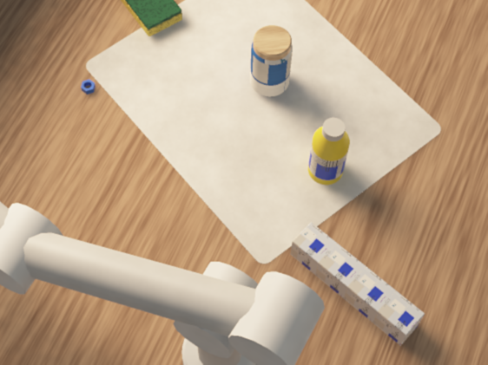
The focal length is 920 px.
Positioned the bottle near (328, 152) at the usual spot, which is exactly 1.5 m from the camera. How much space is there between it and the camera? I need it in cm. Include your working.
Distance ≈ 150.0 cm, as given
There's nothing to calculate: the depth is 150.0 cm.
